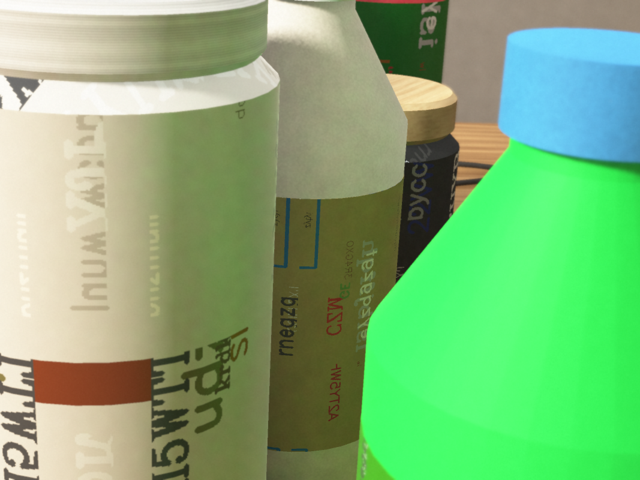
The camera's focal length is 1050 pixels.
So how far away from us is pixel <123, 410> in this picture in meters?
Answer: Depth: 0.22 metres.
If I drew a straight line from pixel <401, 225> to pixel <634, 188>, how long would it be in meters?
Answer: Looks like 0.234 metres.
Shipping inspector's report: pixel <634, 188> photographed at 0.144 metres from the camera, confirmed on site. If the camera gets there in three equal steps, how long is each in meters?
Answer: That comes to 0.048 metres.
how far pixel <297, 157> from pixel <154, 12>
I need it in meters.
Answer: I get 0.086 metres.
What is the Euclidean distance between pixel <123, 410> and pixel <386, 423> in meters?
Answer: 0.081 metres
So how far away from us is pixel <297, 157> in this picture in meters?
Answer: 0.277 metres from the camera.
